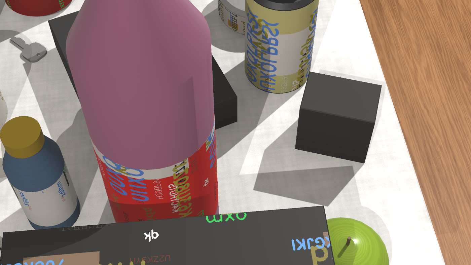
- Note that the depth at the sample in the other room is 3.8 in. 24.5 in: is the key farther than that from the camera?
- yep
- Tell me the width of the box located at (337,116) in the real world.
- 2.6 in
